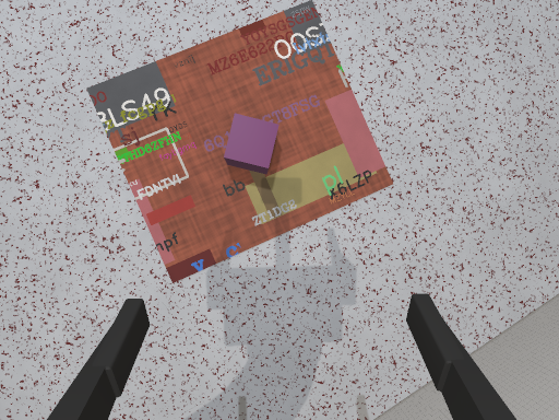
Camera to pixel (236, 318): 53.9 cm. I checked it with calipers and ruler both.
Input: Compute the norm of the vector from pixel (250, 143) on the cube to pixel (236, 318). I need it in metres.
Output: 0.27 m
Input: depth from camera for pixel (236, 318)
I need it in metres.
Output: 0.539 m
